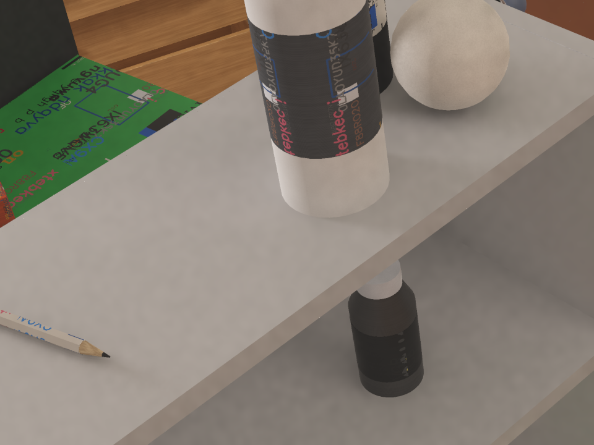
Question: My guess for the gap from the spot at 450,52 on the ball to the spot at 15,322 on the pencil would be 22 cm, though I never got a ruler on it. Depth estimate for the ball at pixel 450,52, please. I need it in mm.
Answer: The ball at pixel 450,52 sits about 721 mm away.

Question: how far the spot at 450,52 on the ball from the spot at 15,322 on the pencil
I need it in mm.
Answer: Approximately 270 mm.

